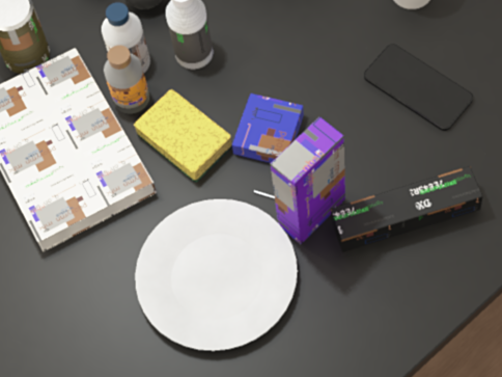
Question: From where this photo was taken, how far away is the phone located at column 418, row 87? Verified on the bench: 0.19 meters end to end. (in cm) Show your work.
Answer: Physical size ≈ 19.0 cm, as given
Edges: (376, 59), (460, 114)
Size in pixels = √((460 − 376)² + (114 − 59)²) = 100 px
Focal length ≈ 1340 px
Depth = focal length × physical size / size in pixels = 1340 × 19.0 / 100 = 254.6 cm
